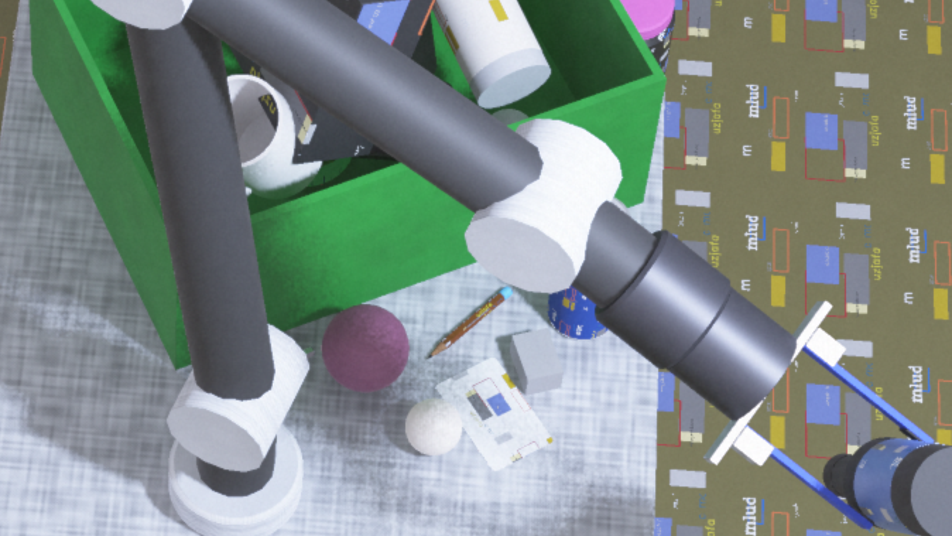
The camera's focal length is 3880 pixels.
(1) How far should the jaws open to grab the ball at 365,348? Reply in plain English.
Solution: Something like 6 cm.
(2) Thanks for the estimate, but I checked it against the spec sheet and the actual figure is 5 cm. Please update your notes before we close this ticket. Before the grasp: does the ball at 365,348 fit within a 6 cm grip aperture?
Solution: yes
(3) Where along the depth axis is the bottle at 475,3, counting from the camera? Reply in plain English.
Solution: 228 cm.
